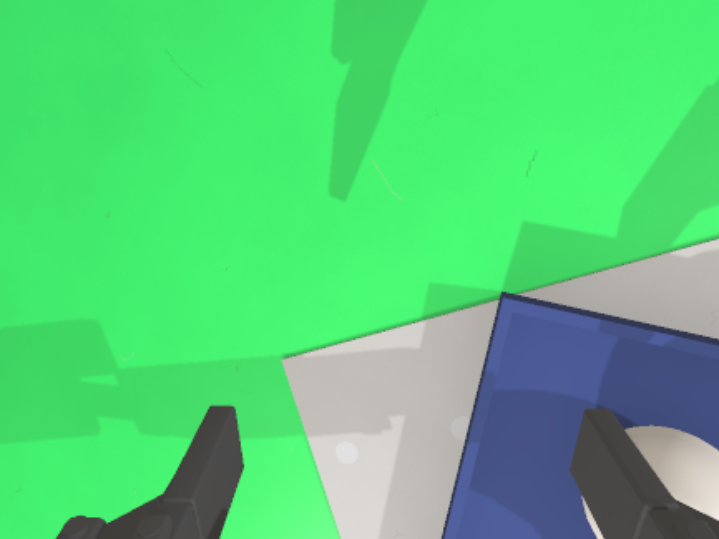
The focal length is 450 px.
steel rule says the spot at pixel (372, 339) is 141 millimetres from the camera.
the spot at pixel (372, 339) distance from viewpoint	141 millimetres
